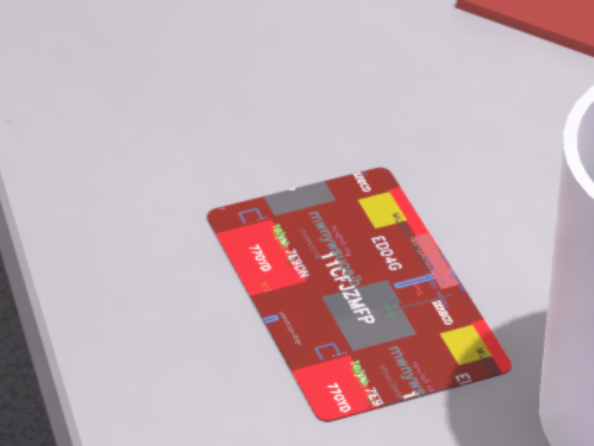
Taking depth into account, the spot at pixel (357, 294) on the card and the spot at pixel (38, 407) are 40.7 inches apart.
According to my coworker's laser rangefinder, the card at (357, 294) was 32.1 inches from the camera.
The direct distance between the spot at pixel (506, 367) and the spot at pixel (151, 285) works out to 4 inches.
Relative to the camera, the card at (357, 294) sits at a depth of 32.1 inches.
